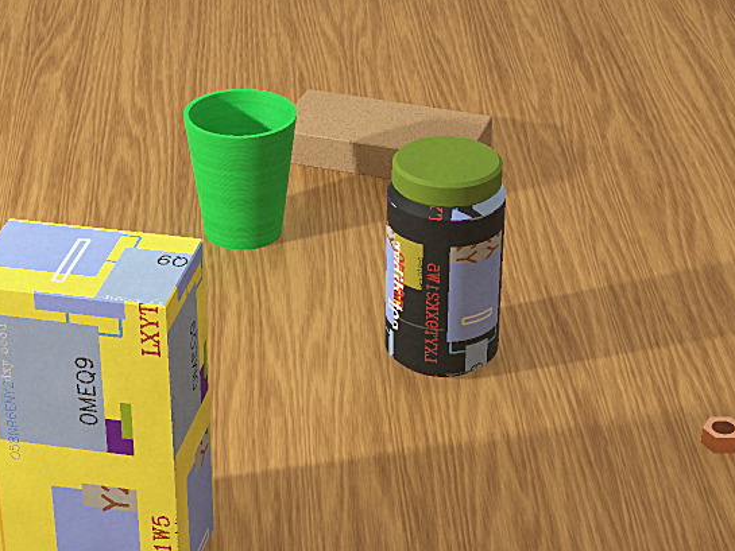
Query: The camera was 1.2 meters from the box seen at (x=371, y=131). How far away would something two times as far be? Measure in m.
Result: 2.4 meters.
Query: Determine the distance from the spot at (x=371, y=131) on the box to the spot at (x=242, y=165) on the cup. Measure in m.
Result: 0.143 meters.
